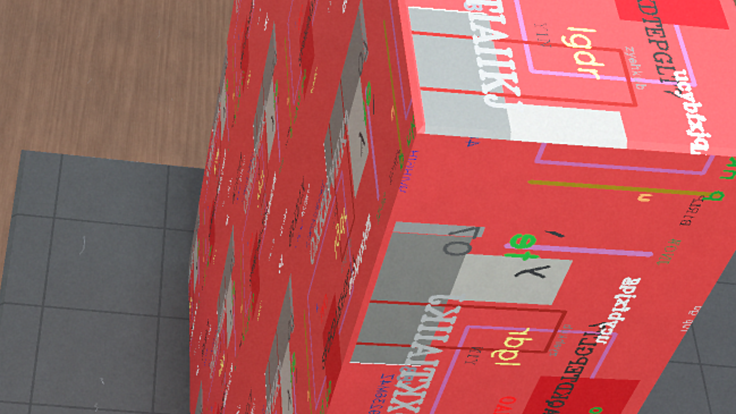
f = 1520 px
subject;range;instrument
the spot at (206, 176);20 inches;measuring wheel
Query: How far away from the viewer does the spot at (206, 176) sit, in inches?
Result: 20 inches
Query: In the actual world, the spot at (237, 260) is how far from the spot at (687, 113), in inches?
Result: 8 inches
